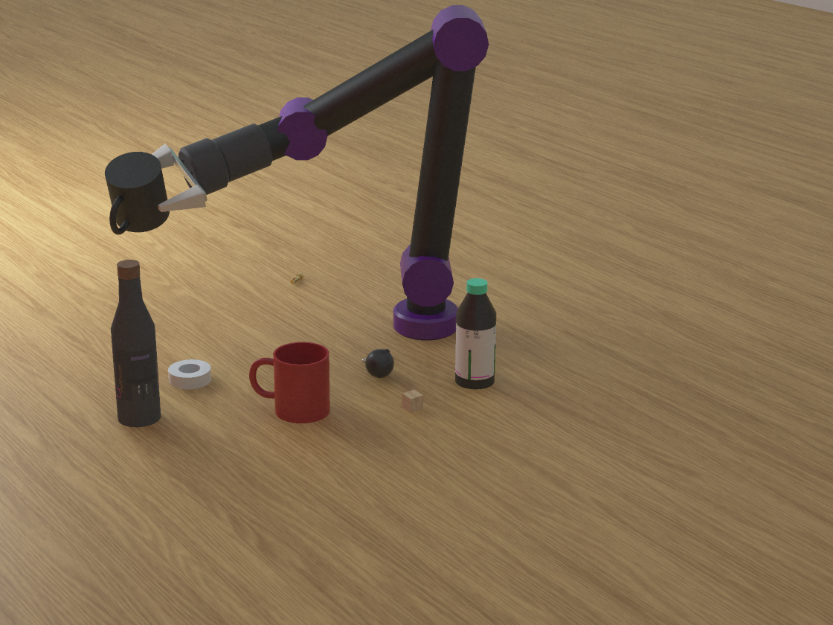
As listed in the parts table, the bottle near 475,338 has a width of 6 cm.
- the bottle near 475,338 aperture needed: 6 cm
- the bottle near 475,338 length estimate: 17 cm
